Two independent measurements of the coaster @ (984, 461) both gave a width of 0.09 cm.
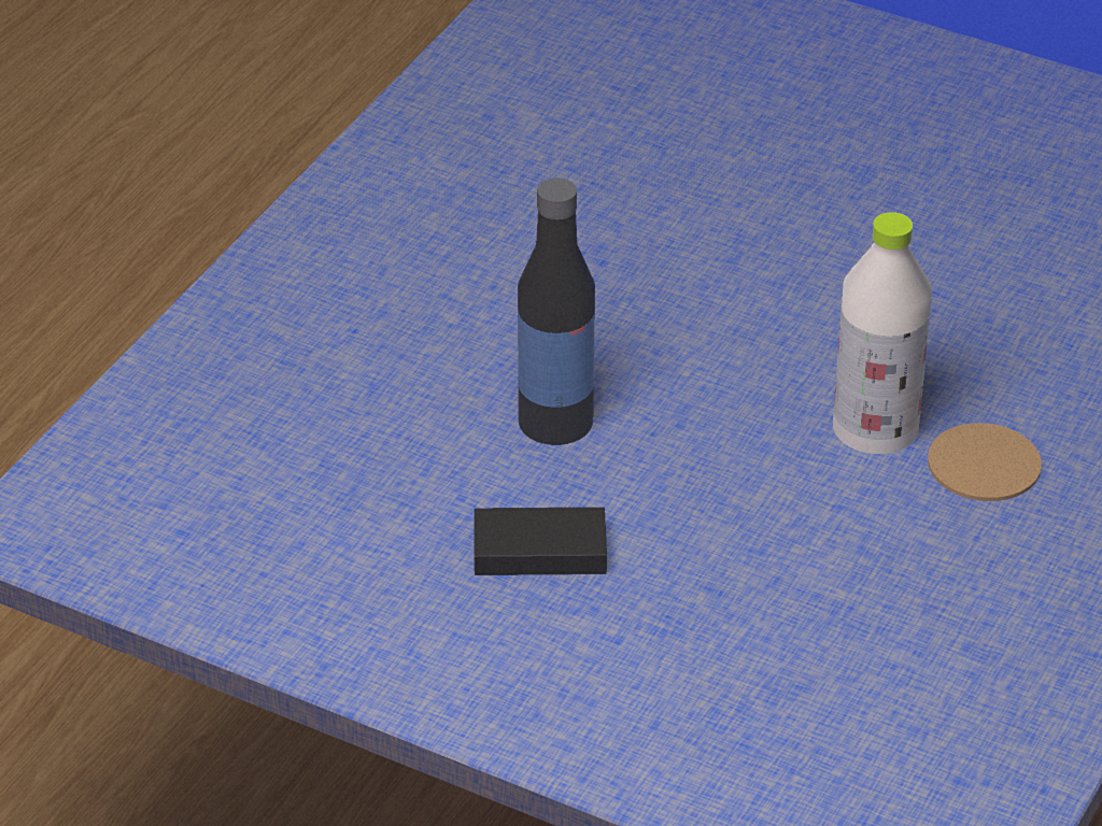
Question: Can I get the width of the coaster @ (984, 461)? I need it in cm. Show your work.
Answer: 0.09 cm can't be right, so I'll go by the picture.
Depth: about 270.1 cm
Endpoints: (928, 461), (1041, 461)
Size in the image = 1041 - 928 = 113 px
Focal length: about 3420 px
True size = depth * size in the image / focal length = 270.1 * 113 / 3420 = 8.9 cm
